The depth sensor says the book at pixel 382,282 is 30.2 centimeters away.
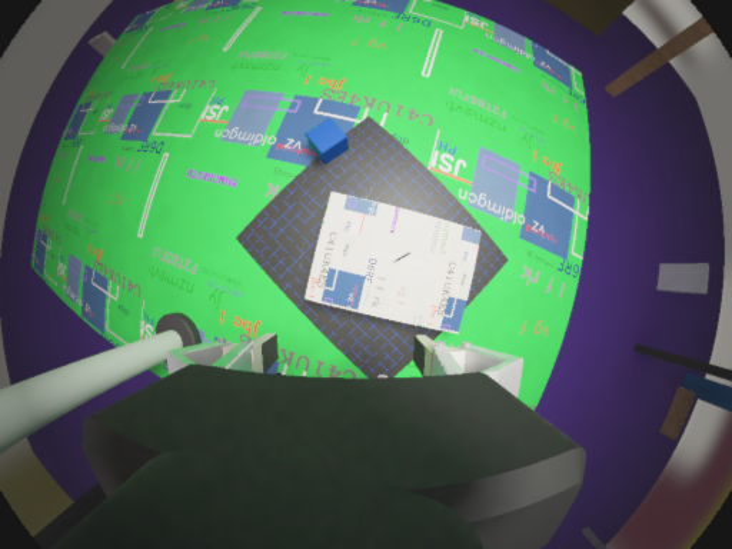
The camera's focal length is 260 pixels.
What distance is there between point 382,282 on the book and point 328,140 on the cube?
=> 18.3 centimeters.
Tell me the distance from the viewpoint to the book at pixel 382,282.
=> 30.2 centimeters.
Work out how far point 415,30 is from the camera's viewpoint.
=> 32.5 centimeters.
